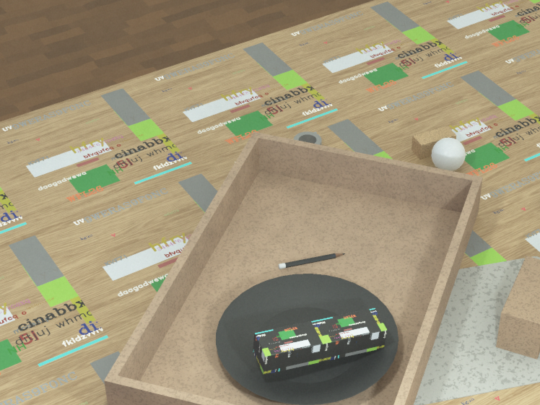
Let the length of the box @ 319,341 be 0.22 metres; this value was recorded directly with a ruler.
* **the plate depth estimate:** 2.15 metres
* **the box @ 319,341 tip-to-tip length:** 0.22 metres
